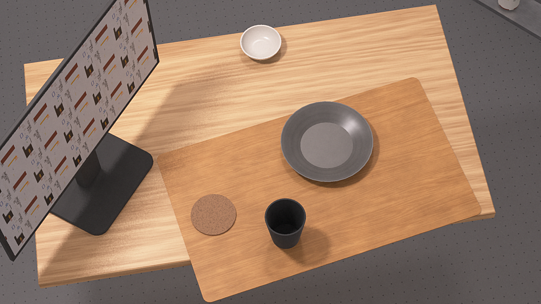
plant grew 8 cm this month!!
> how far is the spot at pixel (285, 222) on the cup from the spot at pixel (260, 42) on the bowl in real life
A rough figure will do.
46 cm.
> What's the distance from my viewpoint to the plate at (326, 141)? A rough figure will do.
245 cm.
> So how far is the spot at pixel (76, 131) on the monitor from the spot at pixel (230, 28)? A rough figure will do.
141 cm.
